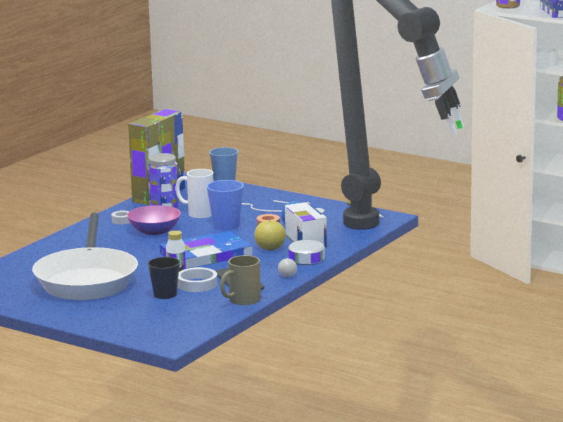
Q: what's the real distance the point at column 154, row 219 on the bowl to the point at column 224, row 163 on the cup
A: 0.31 m
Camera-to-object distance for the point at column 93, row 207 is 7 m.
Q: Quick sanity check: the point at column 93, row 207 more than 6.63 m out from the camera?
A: Yes
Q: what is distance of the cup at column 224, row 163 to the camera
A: 4.72 m
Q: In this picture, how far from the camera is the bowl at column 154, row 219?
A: 4.5 m
